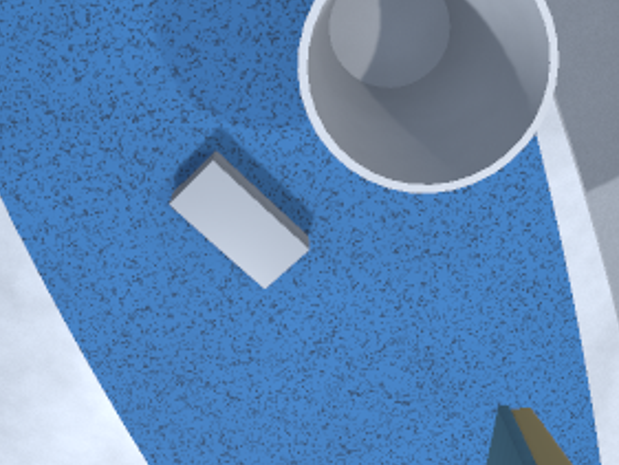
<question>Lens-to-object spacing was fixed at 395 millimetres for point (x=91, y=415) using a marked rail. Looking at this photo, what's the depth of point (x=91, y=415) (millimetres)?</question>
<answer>395 millimetres.</answer>
